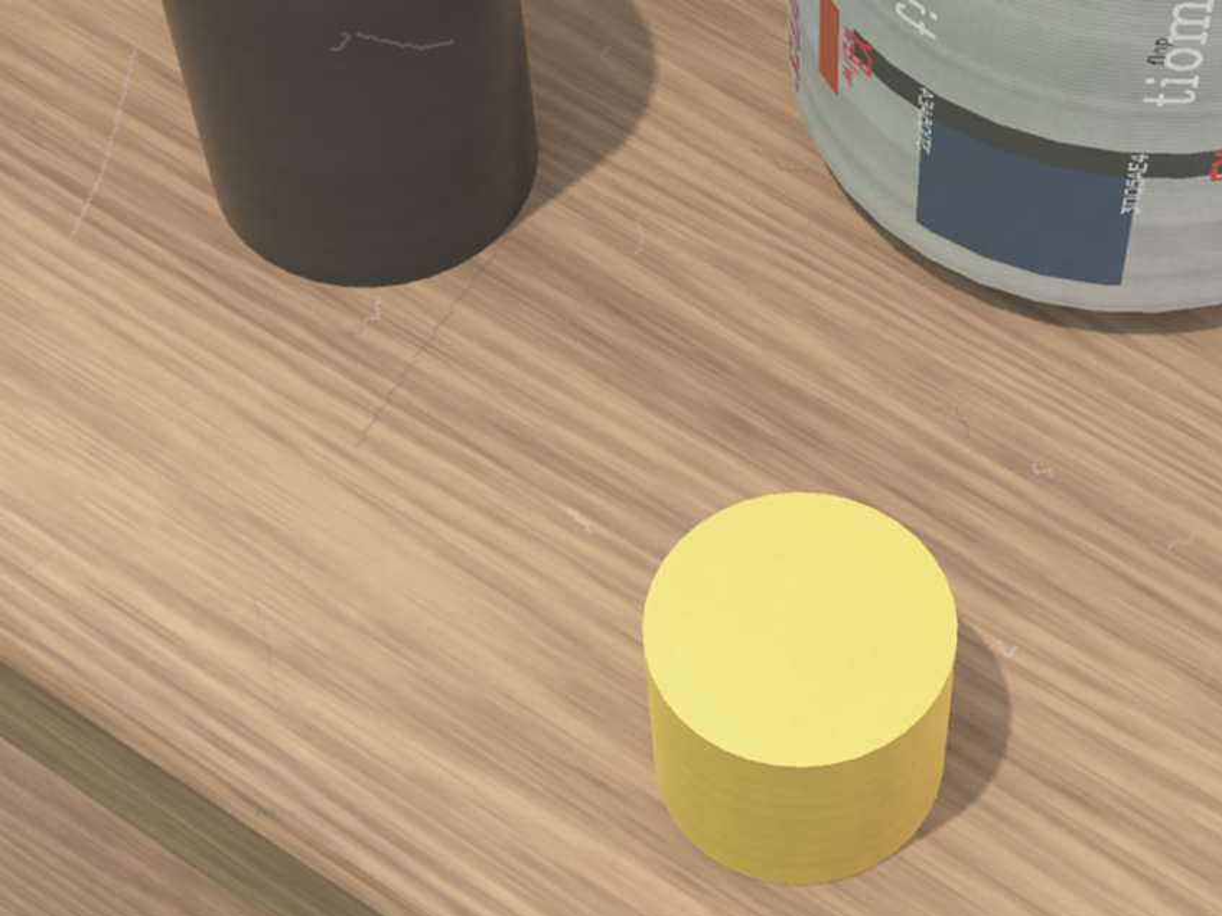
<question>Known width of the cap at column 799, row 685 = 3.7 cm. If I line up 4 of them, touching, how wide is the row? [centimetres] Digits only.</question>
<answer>14.8</answer>
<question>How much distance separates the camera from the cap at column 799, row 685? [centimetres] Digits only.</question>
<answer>34.8</answer>
